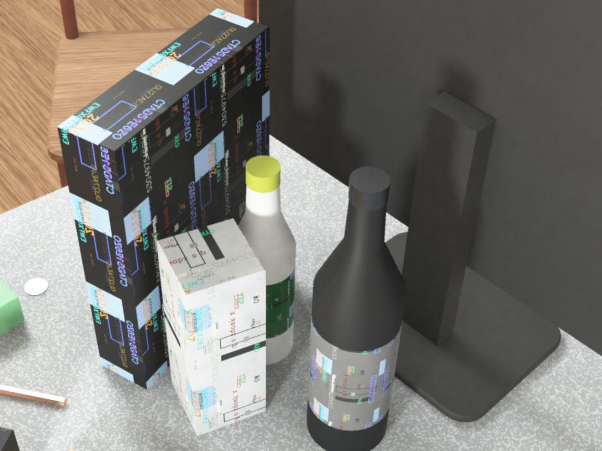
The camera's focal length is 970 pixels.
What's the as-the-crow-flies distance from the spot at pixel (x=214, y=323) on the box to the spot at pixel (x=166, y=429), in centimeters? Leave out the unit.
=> 15.6
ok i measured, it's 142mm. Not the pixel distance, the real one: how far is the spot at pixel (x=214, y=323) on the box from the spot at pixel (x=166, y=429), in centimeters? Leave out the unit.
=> 14.2
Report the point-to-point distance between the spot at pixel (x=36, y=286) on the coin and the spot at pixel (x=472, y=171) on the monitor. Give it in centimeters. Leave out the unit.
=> 44.3
